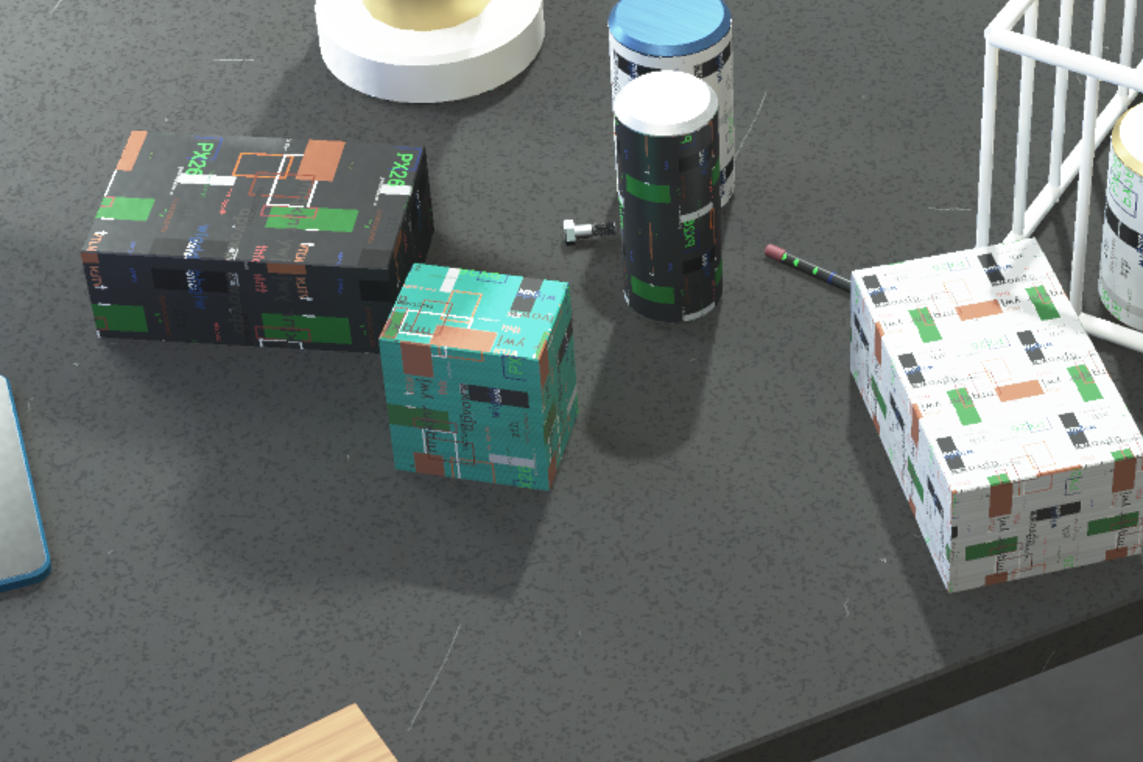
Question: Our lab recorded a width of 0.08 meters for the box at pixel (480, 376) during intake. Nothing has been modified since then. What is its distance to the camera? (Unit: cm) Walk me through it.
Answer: Real size ≈ 8.0 cm (given)
Edges: (382, 364), (575, 389)
Size in the image = √((575 − 382)² + (389 − 364)²) = 195 px
Focal length ≈ 2890 px
Depth = focal length × real size / size in the image = 2890 × 8.0 / 195 = 118.6 cm
